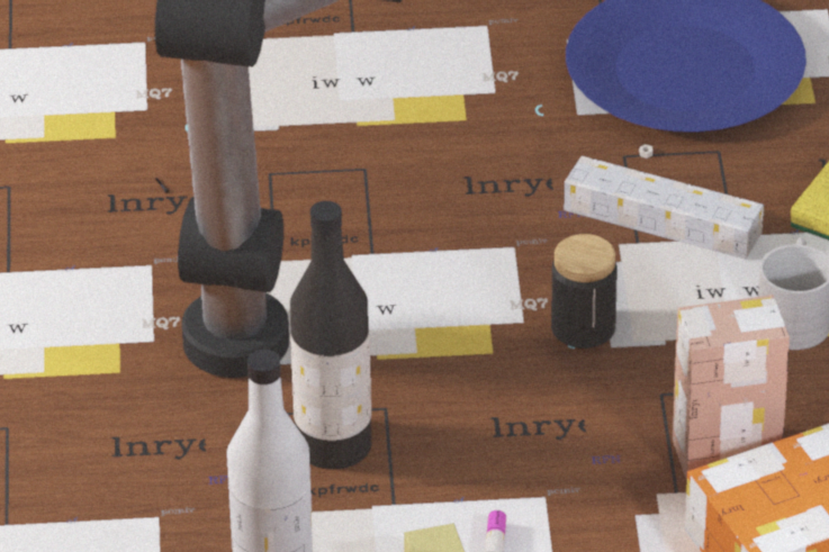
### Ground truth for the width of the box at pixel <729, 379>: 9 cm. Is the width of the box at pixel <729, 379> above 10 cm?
No.

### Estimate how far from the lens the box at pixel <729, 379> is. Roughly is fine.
Roughly 355 cm.

